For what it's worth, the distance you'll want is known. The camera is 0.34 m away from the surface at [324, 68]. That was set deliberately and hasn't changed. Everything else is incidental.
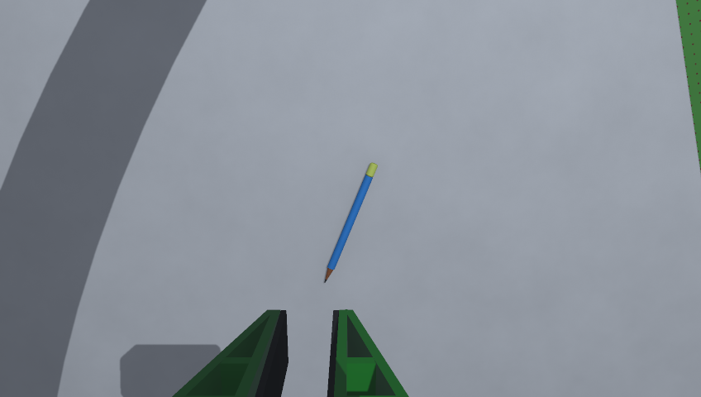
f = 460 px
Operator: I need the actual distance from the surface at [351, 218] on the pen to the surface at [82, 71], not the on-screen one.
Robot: 0.225 m
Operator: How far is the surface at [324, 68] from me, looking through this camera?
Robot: 0.34 m
